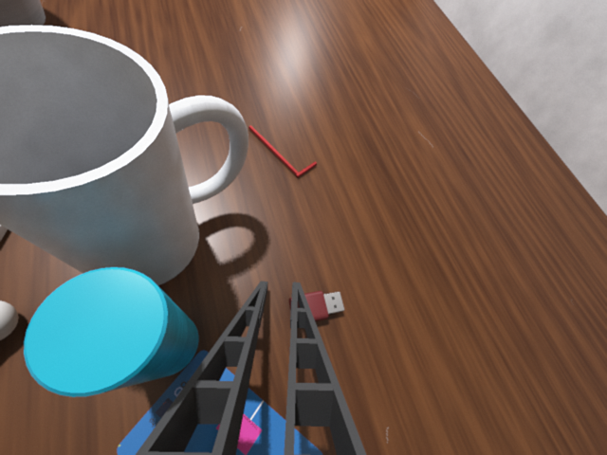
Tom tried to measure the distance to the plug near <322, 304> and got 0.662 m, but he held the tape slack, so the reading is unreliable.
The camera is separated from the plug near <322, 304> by 0.168 m.
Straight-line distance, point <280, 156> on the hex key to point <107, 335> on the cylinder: 0.173 m.
